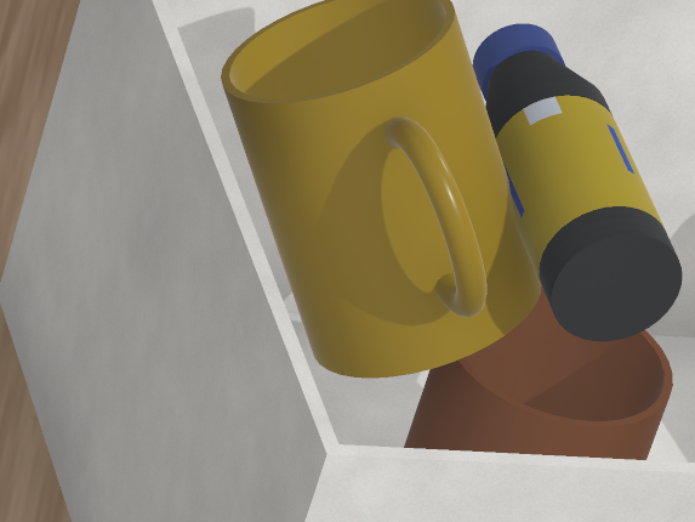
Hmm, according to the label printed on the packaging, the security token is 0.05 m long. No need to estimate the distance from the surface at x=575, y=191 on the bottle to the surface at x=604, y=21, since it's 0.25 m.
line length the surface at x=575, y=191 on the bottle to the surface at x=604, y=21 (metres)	0.25
